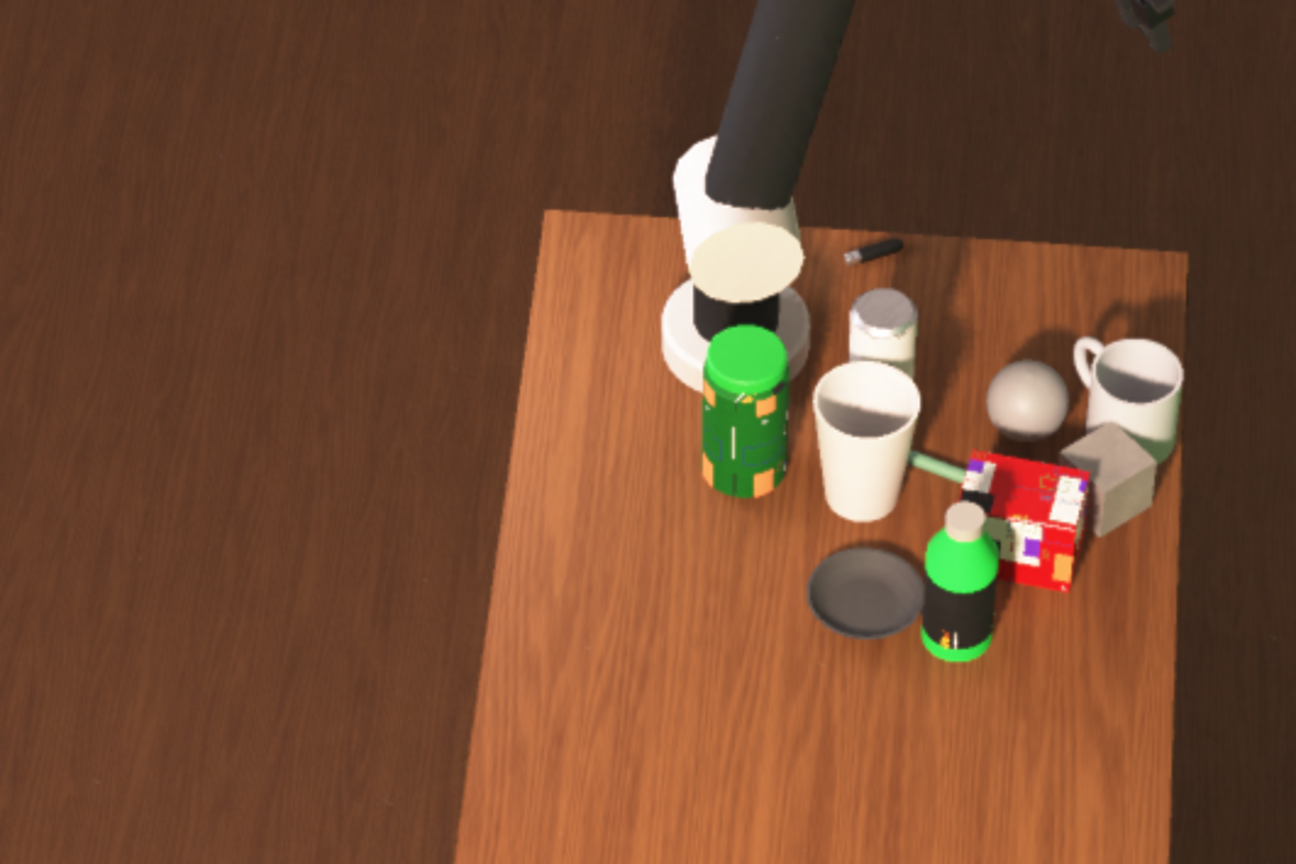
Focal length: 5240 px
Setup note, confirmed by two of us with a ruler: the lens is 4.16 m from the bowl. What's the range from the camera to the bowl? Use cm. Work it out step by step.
Distance = 416.0 cm, as given
Answer: 416.0 cm
